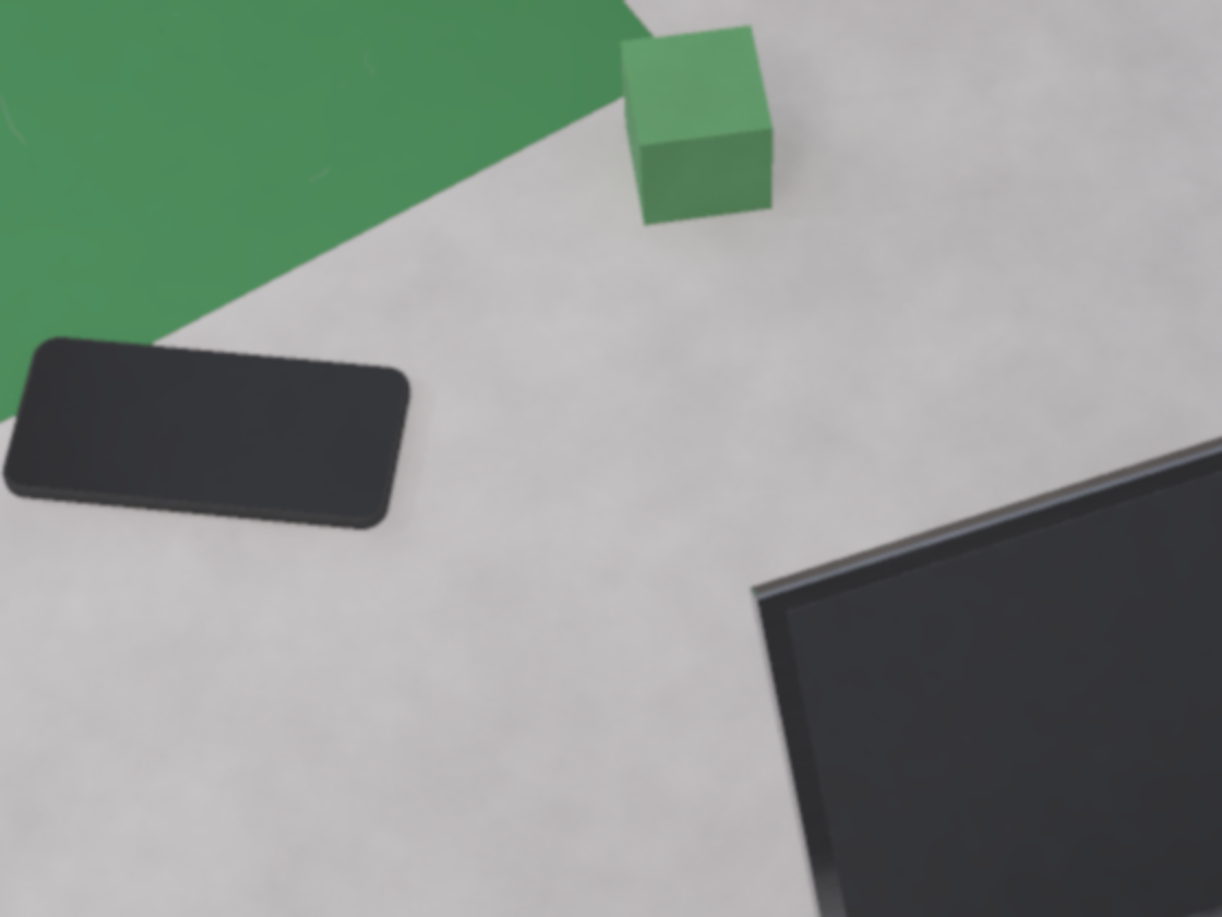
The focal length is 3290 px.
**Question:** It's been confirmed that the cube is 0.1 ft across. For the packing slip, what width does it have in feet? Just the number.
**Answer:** 0.1

